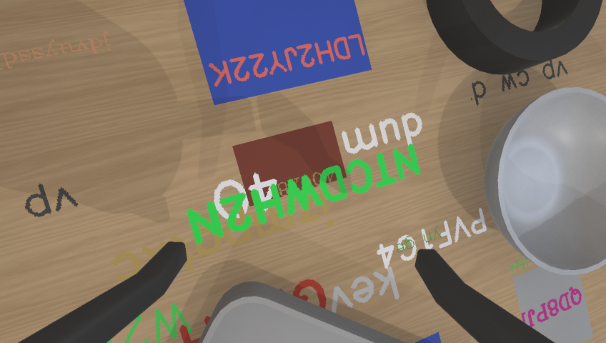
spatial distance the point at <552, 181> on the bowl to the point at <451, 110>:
91 millimeters
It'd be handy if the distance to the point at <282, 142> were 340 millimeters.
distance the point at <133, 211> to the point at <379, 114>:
150 millimeters
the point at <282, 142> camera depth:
154 millimeters
